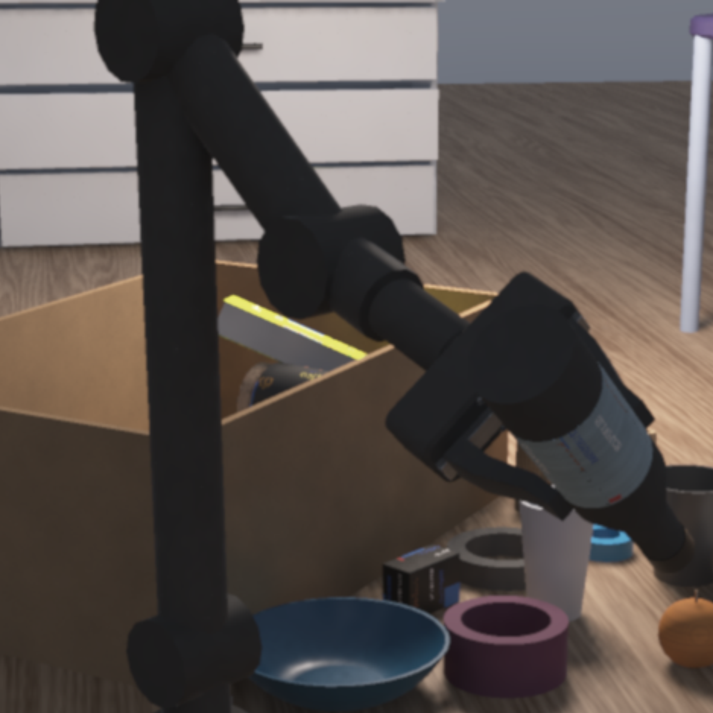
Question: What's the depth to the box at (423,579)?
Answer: 1.601 m

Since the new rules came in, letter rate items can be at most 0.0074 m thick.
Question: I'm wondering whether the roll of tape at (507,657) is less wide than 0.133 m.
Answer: yep

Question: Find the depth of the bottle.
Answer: 0.929 m

